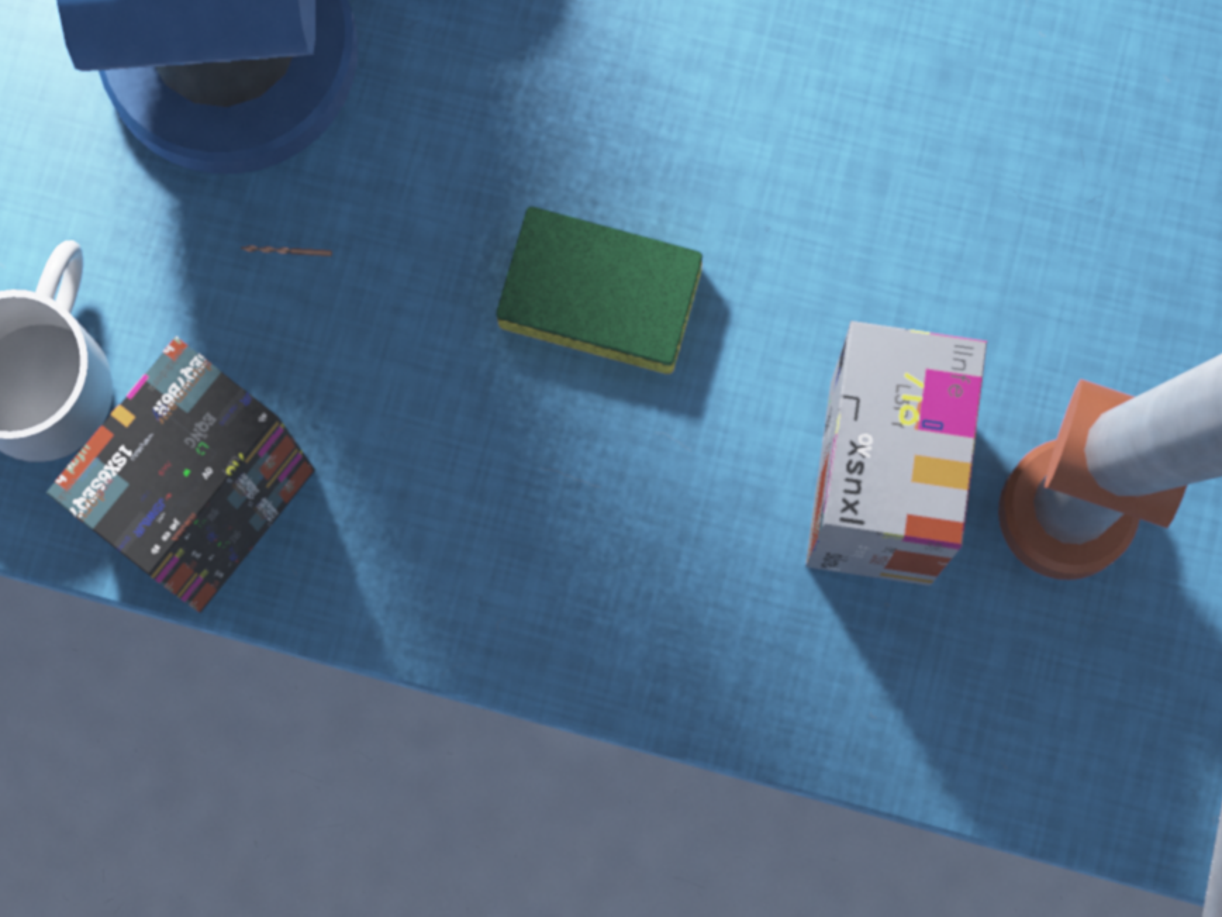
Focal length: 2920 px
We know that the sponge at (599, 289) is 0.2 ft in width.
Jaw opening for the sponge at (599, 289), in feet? 0.2
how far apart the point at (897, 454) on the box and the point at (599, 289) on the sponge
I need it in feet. 0.7
